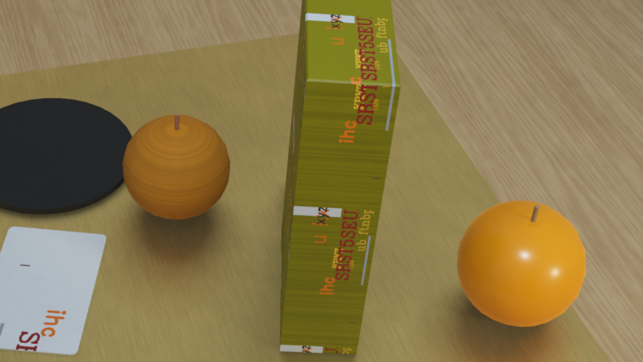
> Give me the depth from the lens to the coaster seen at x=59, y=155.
685mm.
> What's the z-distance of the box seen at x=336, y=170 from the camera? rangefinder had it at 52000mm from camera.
I think there's been a mix-up: it looks like 512mm, not 52000mm.
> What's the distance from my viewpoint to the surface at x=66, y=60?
Maybe 1784mm.
